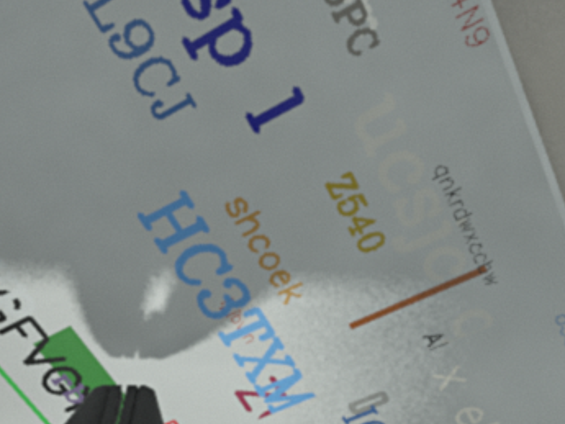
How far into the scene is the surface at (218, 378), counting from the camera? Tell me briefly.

In camera coordinates, the surface at (218, 378) has a depth of 0.125 metres.

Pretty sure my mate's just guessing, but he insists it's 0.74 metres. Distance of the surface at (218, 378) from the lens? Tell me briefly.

The surface at (218, 378) has a depth from the camera of 0.125 metres.

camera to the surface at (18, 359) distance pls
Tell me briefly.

The surface at (18, 359) is at a depth of 0.12 metres.

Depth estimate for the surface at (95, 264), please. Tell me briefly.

The depth of the surface at (95, 264) is 0.111 metres.

